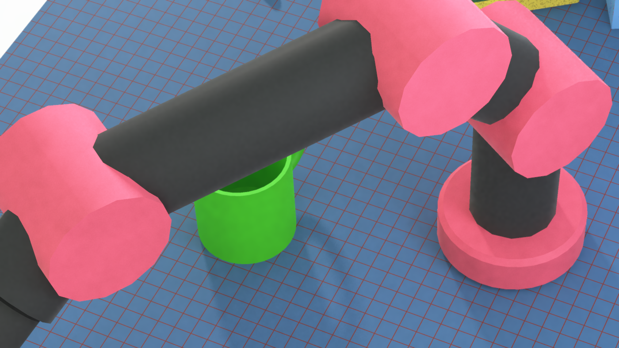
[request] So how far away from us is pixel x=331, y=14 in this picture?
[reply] 107.8 centimeters
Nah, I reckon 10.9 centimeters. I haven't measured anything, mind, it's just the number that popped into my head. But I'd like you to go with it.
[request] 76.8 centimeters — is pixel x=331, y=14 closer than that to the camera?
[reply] no
